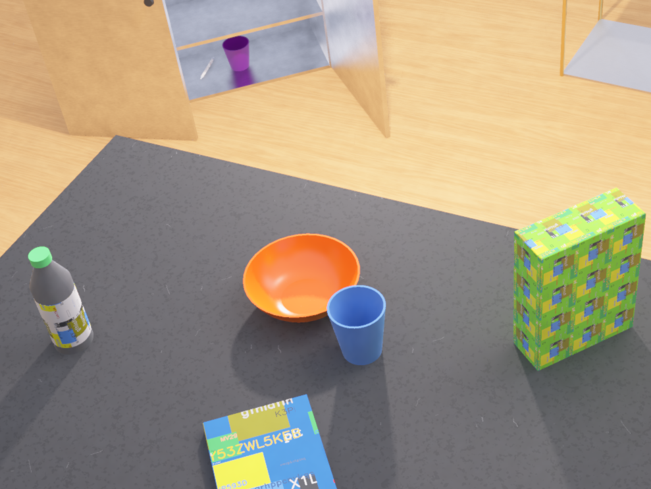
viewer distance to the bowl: 1.7 m
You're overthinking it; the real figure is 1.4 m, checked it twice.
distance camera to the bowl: 1.4 m
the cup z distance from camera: 1.3 m
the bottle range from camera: 1.3 m
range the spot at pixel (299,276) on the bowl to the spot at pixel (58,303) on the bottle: 0.3 m
